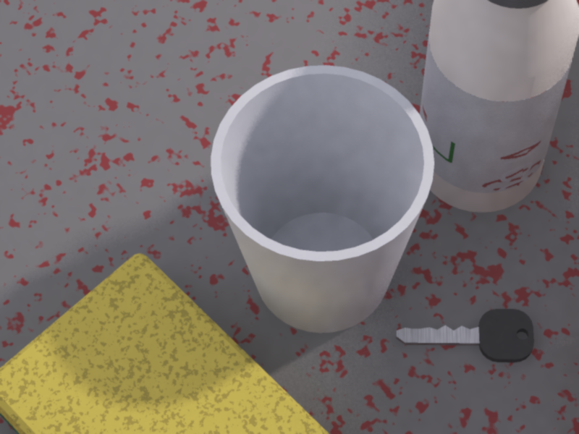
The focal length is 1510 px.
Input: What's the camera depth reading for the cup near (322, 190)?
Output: 518 mm
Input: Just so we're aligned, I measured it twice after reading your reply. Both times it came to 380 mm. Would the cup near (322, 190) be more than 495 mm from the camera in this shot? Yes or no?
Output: no
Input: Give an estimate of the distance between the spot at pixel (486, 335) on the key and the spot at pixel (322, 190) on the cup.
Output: 55 mm
